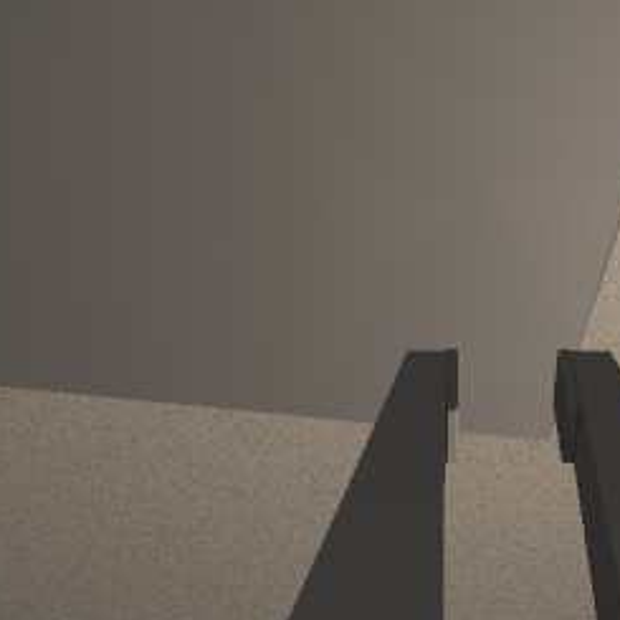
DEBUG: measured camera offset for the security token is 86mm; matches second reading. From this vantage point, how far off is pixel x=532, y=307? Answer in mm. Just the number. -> 379
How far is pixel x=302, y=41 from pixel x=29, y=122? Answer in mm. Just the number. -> 120
